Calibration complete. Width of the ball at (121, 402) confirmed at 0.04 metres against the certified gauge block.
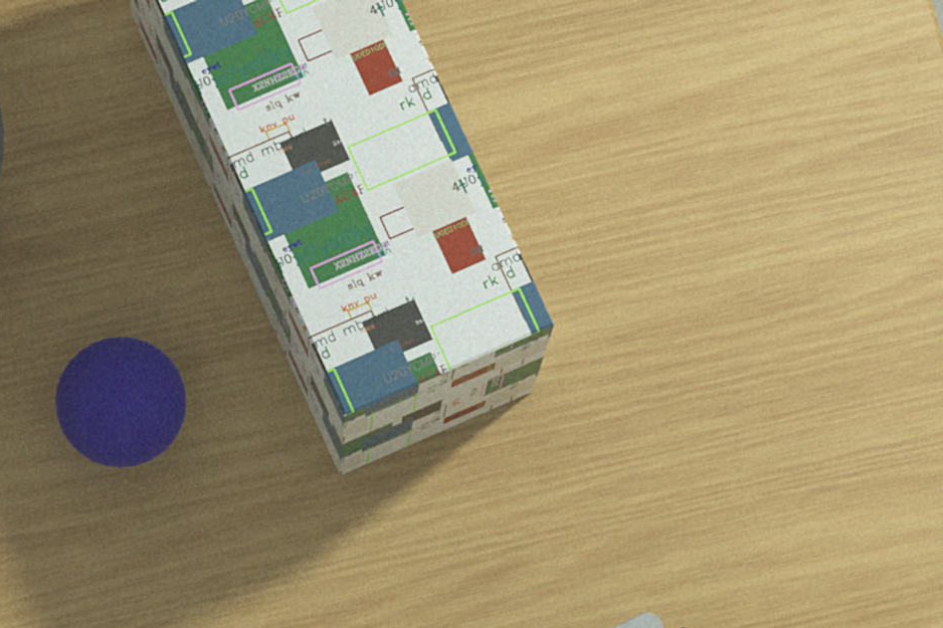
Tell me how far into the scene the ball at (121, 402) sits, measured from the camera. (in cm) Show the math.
Physical size = 4.0 cm (given)
Edges: (55, 402), (185, 402)
Apparent size = 185 - 55 = 130 px
Focal length: about 3670 px
Distance from the camera = focal length * physical size / apparent size = 3670 * 4.0 / 130 = 112.9 cm
